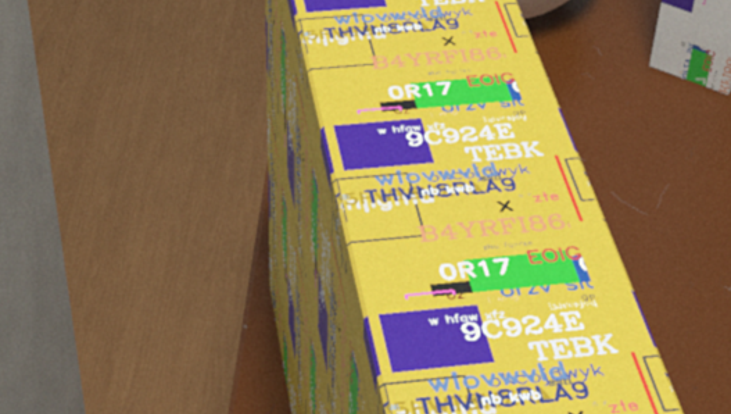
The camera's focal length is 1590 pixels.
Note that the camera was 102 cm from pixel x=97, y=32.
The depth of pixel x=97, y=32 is 102 cm.
